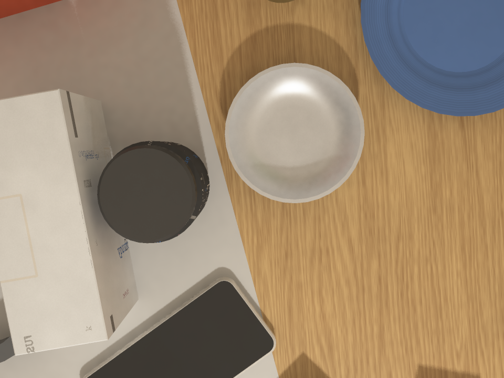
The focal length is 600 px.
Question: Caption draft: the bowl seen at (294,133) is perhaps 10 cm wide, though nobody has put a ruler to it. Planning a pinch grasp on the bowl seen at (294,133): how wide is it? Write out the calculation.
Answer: Depth ≈ 46.6 cm
Edges: (245, 182), (344, 83)
Apparent size = √((344 - 245)² + (182 - 83)²) = 140 px
Physical size = depth · apparent size / focal length = 46.6 · 140 / 600 = 10.9 cm
